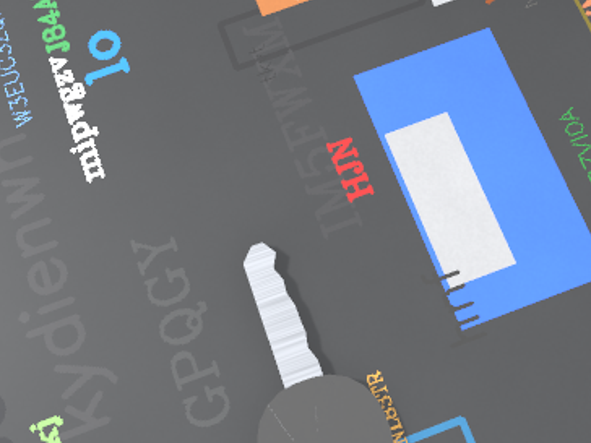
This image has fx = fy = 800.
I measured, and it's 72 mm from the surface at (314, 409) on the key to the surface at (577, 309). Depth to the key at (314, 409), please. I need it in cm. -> 19.8 centimeters
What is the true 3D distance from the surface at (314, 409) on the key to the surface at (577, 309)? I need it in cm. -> 7.2 centimeters
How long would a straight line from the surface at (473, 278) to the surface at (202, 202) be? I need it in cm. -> 7.5 centimeters
